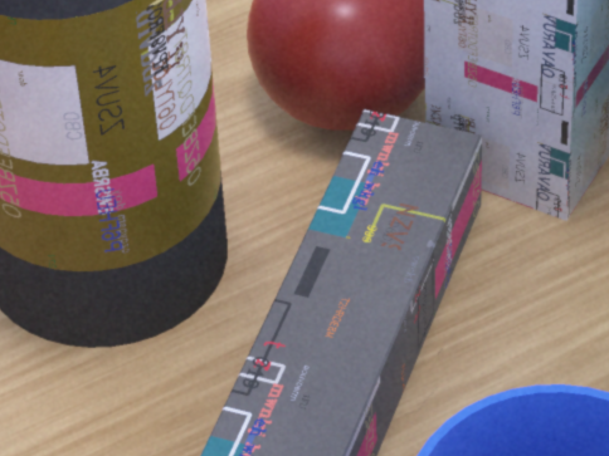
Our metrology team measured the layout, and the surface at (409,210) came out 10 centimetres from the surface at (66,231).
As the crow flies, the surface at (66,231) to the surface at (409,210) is 10 centimetres.
